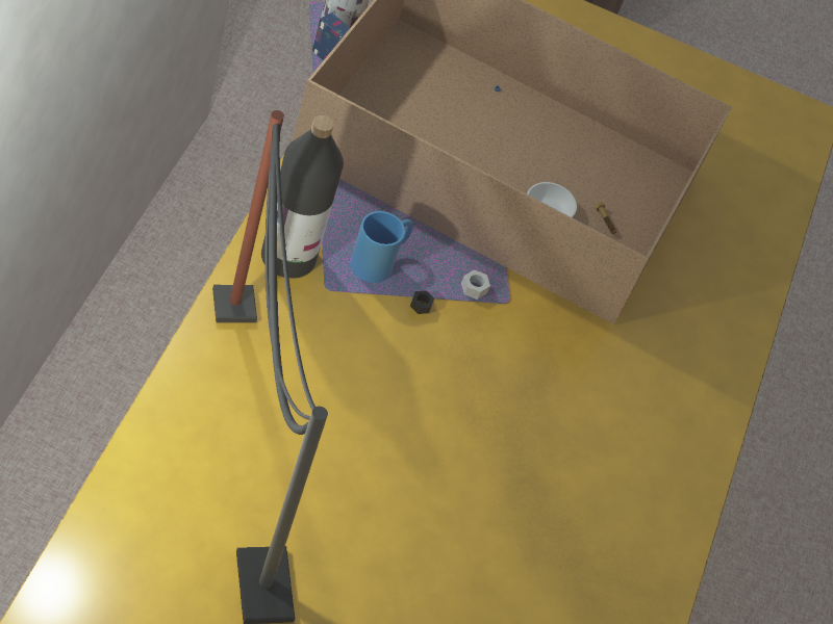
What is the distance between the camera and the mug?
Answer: 2.64 m.
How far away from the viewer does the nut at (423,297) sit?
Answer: 2.71 m.
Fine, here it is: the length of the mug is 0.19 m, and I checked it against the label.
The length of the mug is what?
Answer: 0.19 m.
